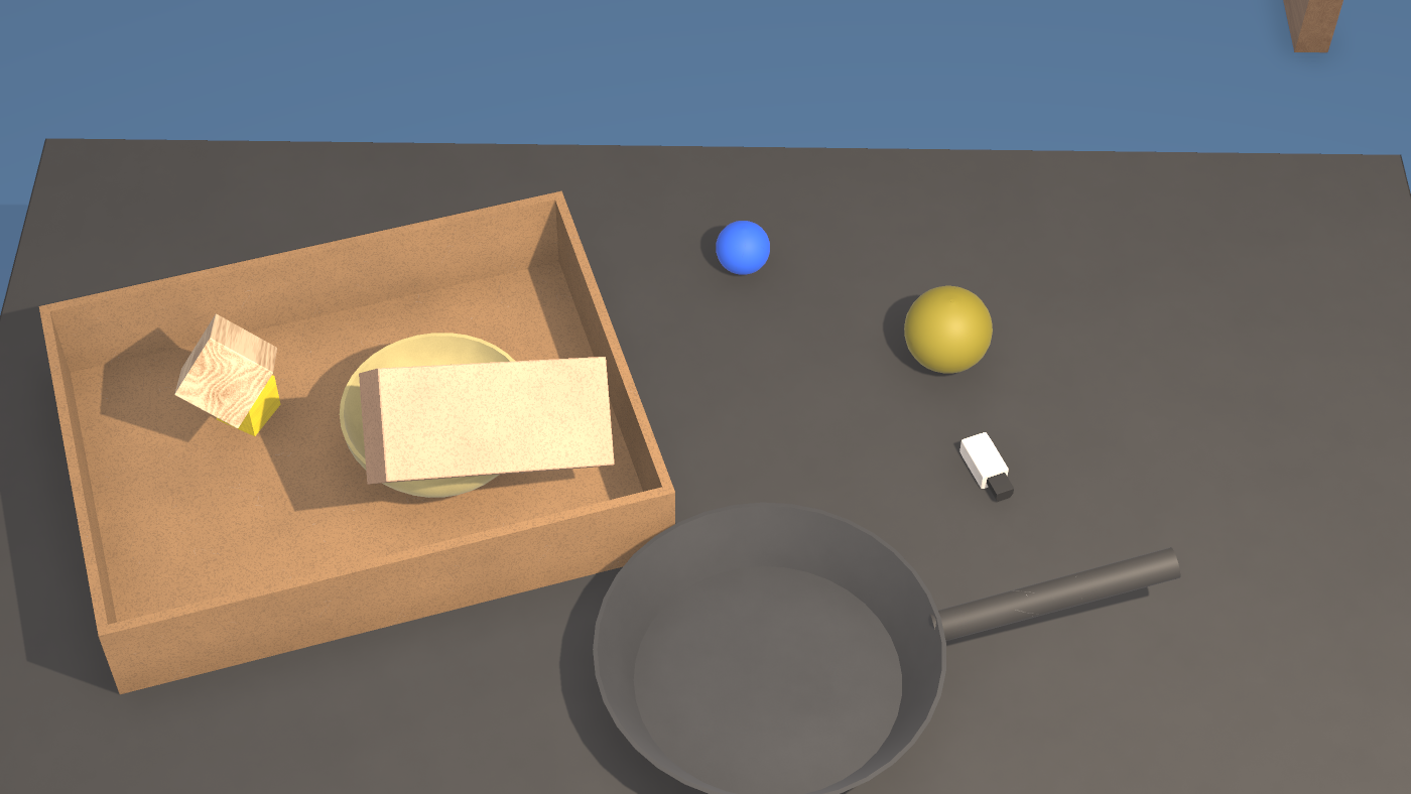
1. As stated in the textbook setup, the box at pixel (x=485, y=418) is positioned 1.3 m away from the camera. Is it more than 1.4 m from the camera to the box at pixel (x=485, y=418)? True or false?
False
